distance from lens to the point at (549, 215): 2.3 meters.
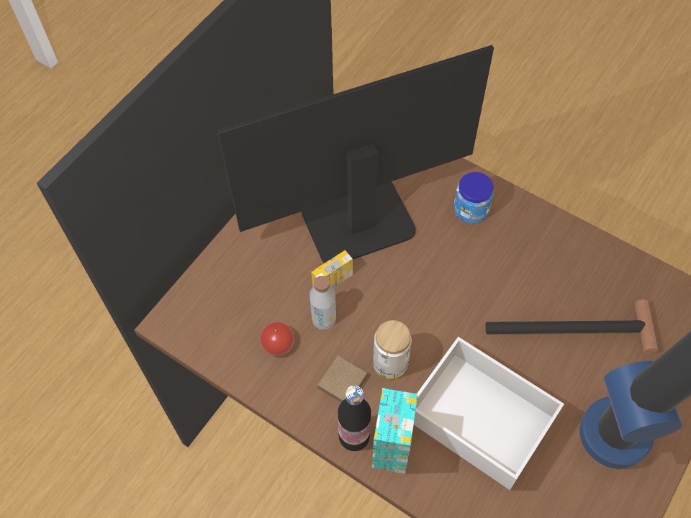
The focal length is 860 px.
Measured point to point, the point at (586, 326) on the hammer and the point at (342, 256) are 0.6 meters apart.
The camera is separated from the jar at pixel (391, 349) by 1.9 meters.
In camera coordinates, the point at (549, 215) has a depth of 2.3 meters.
